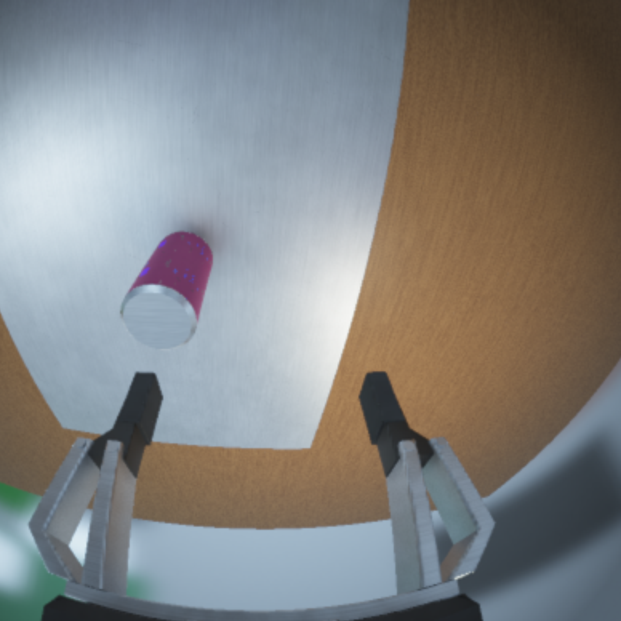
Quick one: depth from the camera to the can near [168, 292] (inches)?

8.6 in.

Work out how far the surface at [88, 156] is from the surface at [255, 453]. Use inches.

96.3 in.

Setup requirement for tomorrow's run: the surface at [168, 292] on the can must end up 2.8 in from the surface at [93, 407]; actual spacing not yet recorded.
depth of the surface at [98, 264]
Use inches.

12.2 in.

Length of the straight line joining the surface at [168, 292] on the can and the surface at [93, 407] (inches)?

16.4 in.

